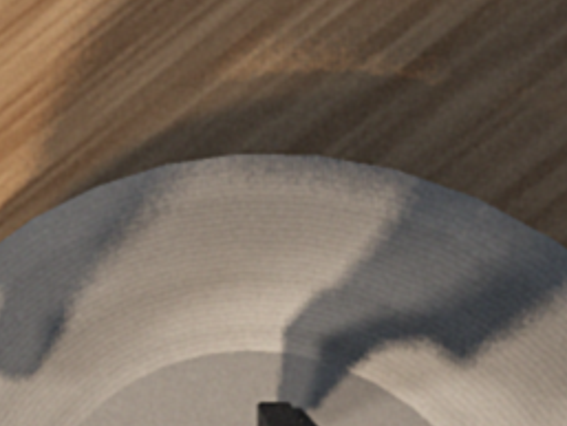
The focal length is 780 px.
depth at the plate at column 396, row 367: 17.1 centimetres.
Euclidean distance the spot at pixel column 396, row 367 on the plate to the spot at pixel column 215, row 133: 7 centimetres.
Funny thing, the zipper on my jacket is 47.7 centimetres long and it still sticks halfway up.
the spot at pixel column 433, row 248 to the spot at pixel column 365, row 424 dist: 4 centimetres.
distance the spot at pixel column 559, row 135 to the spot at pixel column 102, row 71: 10.9 centimetres.
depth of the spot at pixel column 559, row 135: 19.2 centimetres.
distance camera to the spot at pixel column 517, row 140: 19.2 centimetres.
